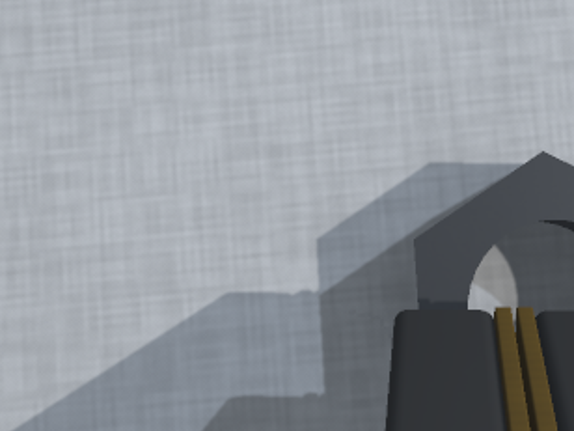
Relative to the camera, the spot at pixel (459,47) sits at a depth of 137mm.
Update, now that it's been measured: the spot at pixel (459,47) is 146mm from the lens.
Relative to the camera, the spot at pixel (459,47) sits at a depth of 146mm.
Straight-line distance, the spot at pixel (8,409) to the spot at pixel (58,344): 13mm.
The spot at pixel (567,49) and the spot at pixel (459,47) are 20mm apart.
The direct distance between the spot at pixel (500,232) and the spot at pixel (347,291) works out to 35mm.
